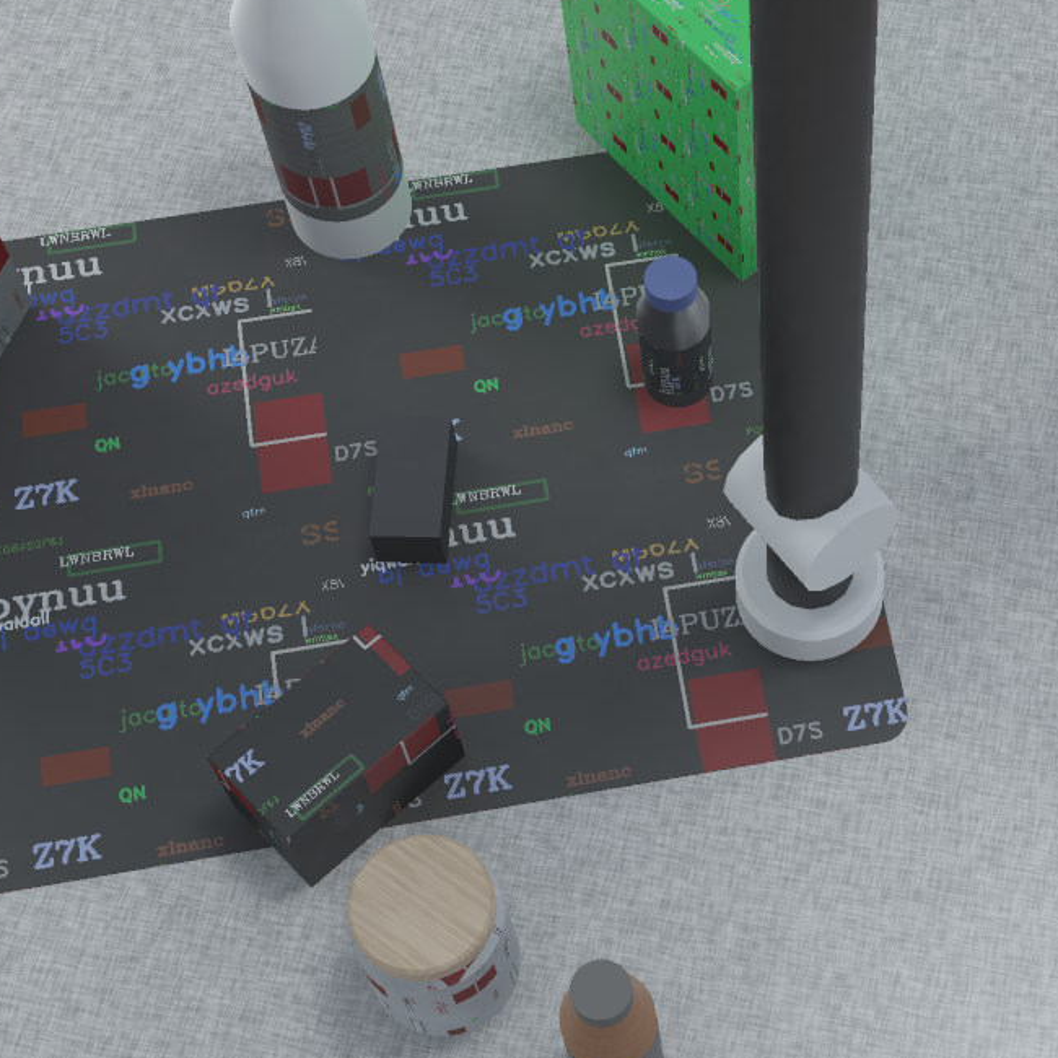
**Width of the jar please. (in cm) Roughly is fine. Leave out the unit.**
8

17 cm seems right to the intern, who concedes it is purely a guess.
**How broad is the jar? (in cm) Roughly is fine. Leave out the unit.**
8

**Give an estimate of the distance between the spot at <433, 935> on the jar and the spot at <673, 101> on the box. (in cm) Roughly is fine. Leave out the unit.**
51

